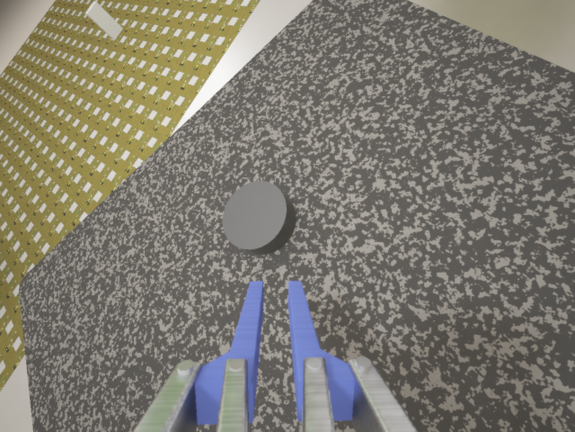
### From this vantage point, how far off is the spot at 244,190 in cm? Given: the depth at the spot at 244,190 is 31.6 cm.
31.6 cm

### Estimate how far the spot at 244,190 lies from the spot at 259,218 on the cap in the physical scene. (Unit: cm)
approx. 4.1 cm

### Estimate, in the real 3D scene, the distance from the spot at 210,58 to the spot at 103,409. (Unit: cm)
approx. 257.8 cm

